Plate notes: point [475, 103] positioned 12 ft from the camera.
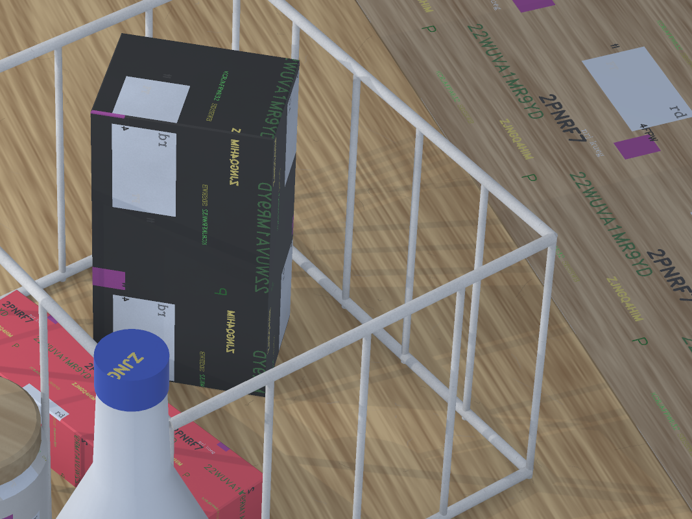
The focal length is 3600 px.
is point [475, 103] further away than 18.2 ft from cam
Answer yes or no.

no

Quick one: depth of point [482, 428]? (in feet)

7 ft

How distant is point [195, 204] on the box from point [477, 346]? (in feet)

0.8 ft

